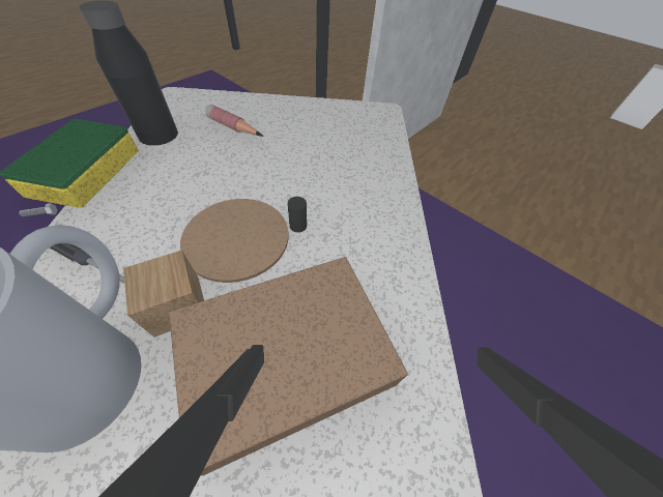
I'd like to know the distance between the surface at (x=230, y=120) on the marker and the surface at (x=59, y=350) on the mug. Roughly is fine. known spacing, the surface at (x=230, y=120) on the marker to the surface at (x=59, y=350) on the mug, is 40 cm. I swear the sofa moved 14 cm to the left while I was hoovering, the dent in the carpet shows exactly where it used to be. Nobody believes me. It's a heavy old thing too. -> 40 cm
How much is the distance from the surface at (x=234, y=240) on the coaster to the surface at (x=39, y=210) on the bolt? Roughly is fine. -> 24 cm
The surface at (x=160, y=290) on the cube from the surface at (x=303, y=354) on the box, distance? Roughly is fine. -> 14 cm
